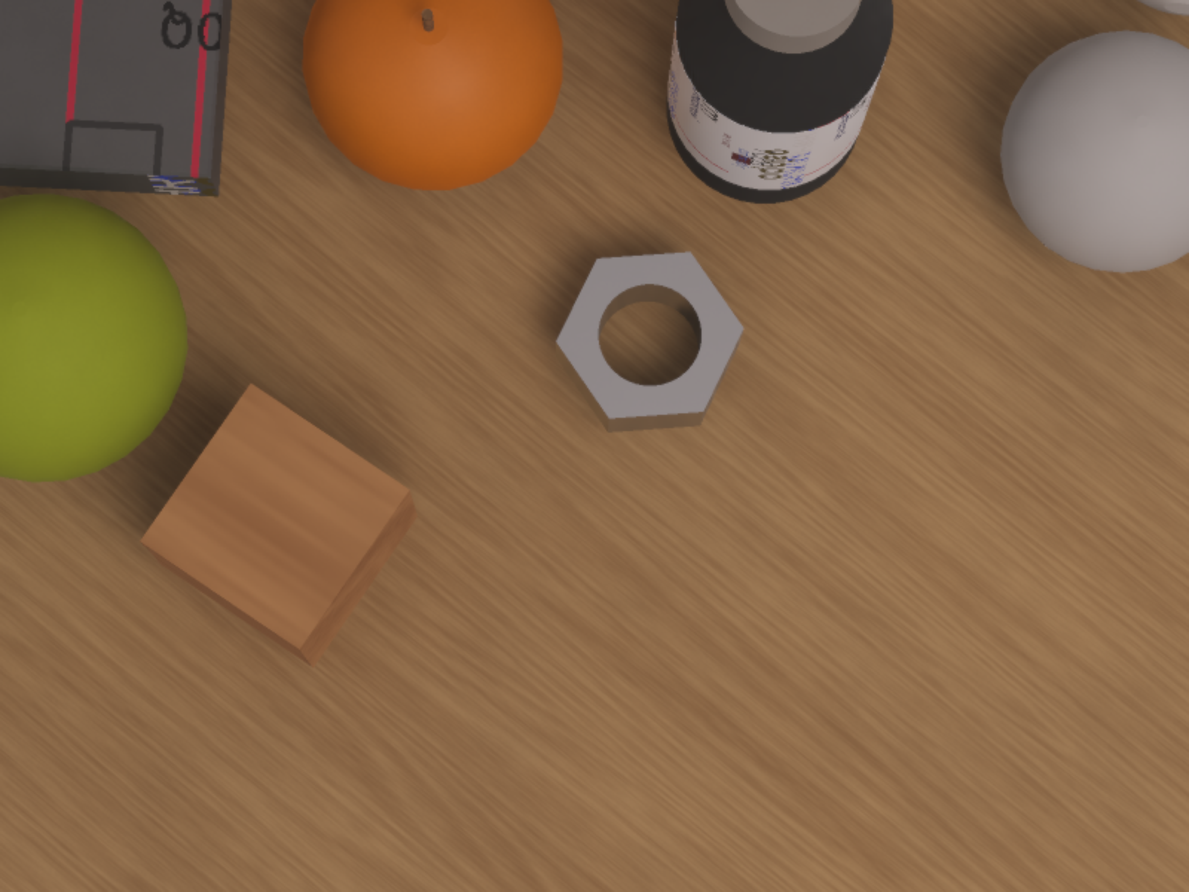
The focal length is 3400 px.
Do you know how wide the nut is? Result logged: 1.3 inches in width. Using the given value, 1.3 inches.
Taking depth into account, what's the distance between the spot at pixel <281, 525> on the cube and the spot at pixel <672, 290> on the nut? 3.3 inches
